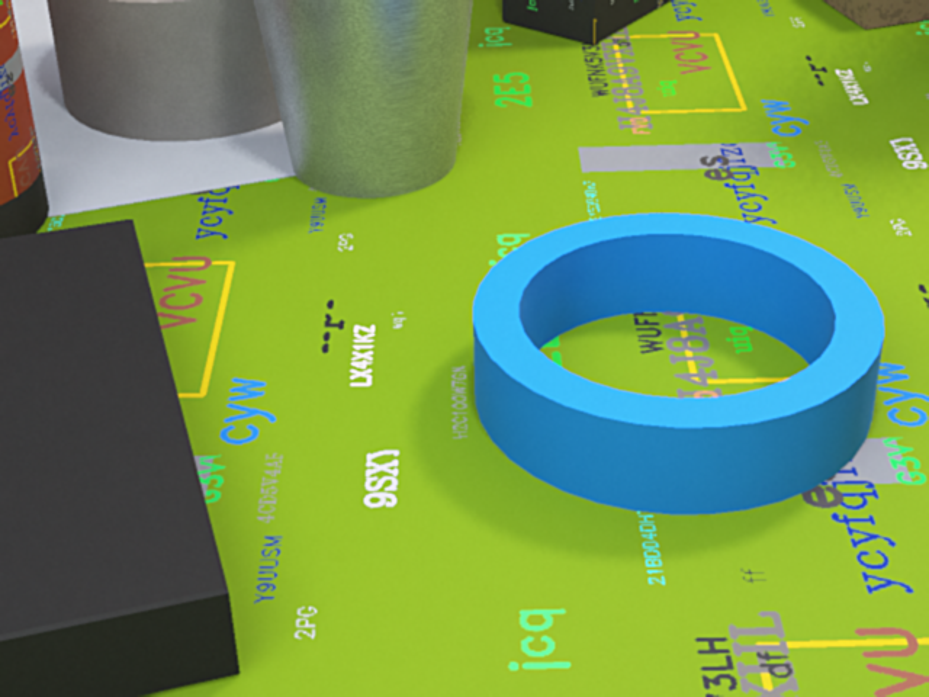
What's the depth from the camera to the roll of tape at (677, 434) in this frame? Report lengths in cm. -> Roughly 34.7 centimeters.
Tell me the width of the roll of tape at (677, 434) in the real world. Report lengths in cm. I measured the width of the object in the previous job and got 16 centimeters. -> 9.3 centimeters, roughly.
